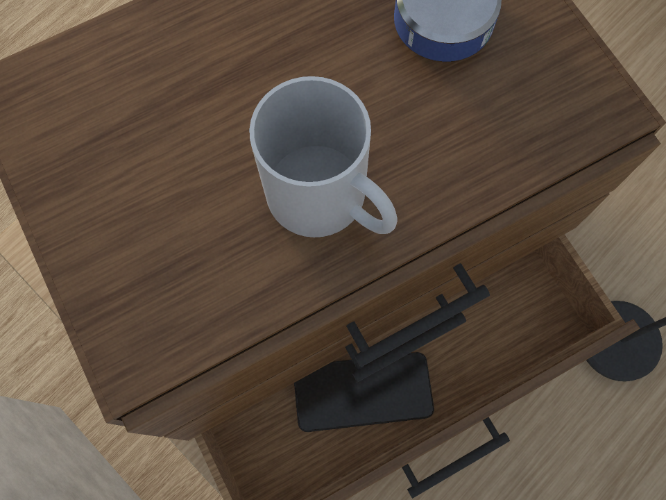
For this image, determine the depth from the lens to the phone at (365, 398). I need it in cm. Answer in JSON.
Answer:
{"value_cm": 80.5}
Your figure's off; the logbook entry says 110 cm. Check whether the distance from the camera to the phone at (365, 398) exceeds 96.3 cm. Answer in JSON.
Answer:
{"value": true}
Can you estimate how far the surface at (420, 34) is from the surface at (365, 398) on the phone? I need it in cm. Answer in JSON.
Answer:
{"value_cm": 59.4}
